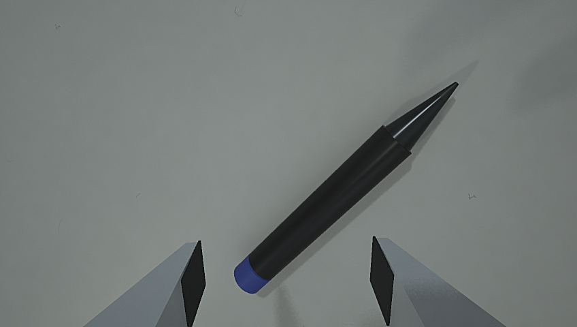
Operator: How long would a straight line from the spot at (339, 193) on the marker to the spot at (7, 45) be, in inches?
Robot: 8.1
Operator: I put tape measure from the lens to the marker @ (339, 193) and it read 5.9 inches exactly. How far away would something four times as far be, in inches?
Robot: 23.6
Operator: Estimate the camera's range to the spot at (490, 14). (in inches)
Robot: 5.3
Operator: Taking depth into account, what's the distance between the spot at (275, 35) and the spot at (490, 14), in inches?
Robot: 3.5
